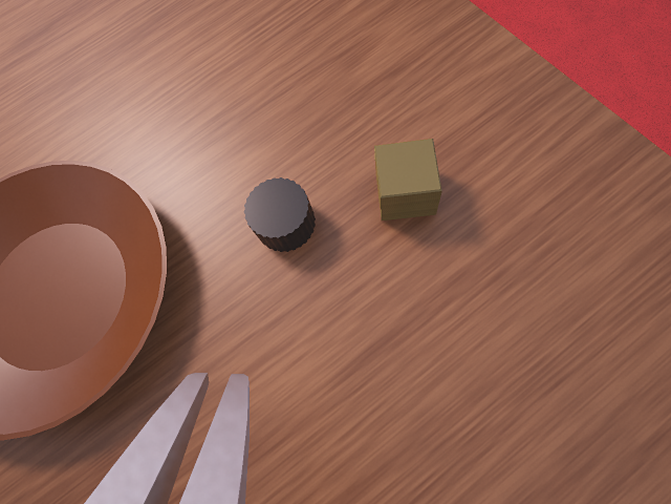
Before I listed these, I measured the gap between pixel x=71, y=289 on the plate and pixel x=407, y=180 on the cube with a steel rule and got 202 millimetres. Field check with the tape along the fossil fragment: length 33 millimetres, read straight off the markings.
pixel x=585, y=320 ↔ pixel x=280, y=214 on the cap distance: 165 millimetres
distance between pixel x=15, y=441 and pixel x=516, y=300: 276 millimetres
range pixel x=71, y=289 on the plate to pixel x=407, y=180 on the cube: 202 millimetres
